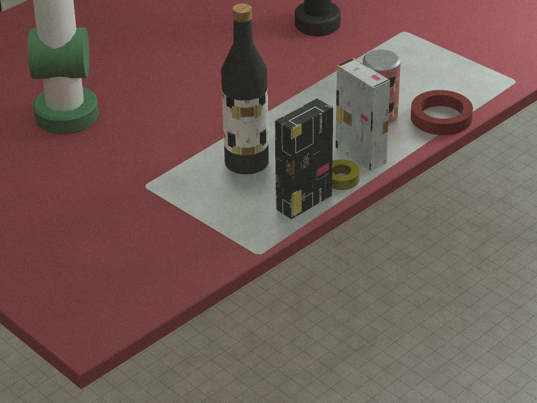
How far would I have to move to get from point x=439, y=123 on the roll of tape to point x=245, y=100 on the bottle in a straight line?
0.38m
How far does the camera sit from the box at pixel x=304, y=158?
2.28m
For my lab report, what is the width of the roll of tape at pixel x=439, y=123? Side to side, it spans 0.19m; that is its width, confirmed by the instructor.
0.19m
